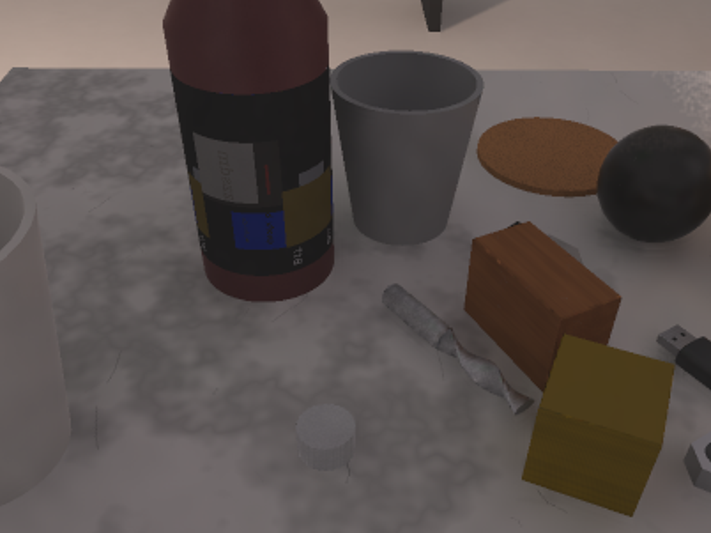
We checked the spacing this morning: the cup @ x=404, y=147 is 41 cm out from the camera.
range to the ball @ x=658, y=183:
41.9 cm
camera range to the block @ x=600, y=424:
28.3 cm
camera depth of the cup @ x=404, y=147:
41 cm
